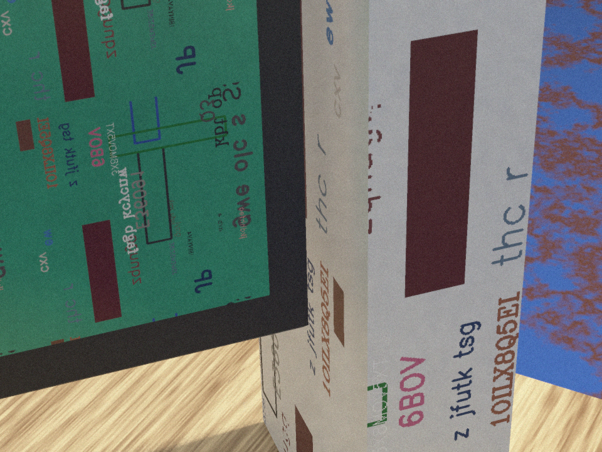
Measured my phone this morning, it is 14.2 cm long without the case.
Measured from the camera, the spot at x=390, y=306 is 27.8 cm away.
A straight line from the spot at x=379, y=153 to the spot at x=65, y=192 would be 6.3 cm long.
